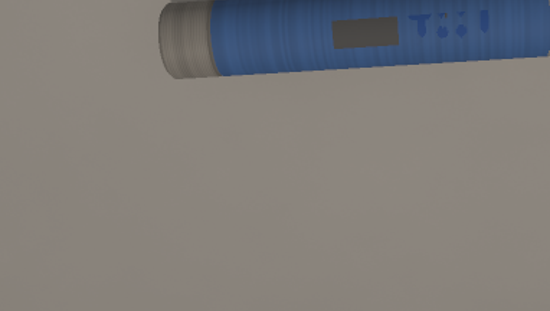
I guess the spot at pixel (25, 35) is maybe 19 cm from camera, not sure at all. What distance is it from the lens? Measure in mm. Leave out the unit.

247

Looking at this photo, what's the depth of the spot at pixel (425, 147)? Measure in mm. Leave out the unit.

248

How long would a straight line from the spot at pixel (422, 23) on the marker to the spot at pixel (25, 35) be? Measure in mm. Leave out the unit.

105

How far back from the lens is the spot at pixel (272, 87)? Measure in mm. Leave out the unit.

244

